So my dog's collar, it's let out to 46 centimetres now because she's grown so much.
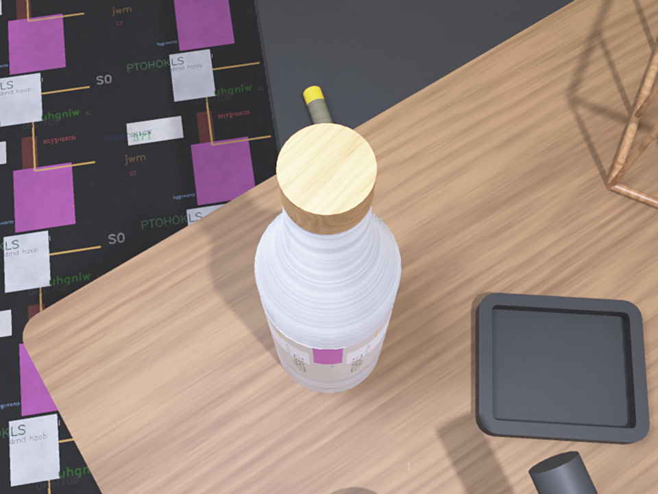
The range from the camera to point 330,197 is 23.8 centimetres.
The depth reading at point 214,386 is 45 centimetres.
